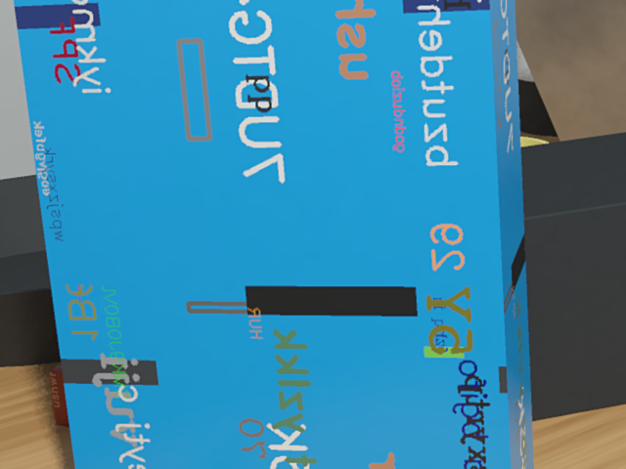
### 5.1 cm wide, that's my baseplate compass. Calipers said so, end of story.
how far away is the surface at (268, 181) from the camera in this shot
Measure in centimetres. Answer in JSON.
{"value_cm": 50.5}

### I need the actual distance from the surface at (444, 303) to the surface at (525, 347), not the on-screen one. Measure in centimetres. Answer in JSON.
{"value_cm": 6.4}

